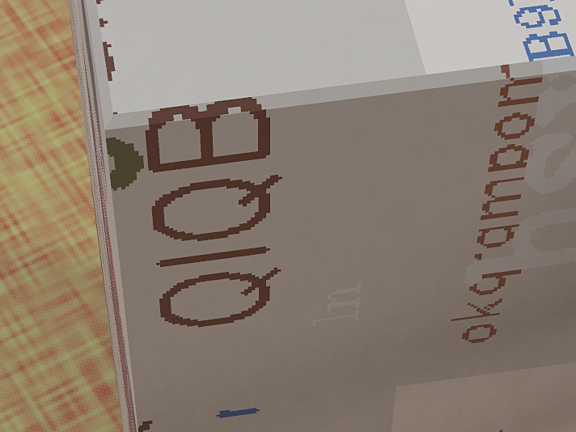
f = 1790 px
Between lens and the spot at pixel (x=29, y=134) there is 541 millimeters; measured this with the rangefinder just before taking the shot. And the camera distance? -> No need to estimate: it's 541 millimeters.
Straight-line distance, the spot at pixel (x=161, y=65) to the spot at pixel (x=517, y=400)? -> I get 60 millimeters.
